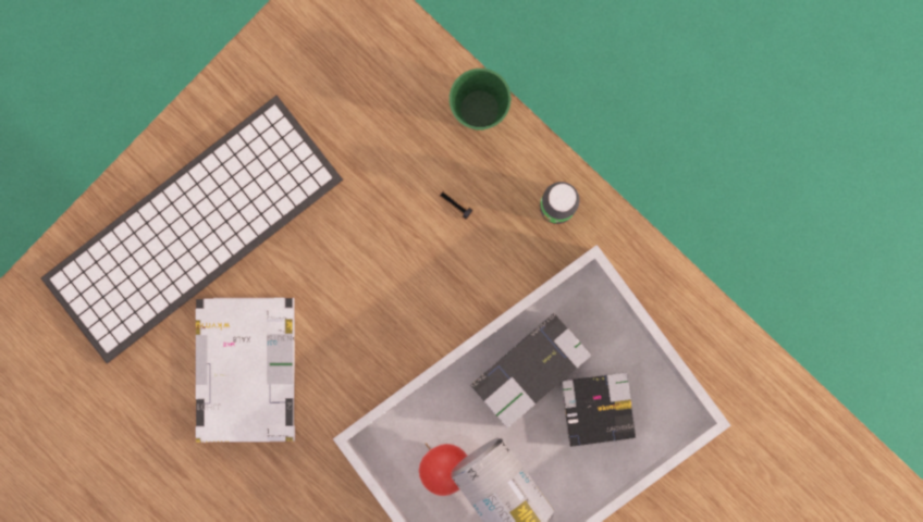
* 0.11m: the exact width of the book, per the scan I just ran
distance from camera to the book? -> Depth: 2.22m.
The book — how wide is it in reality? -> I'll go with the given 0.11m.
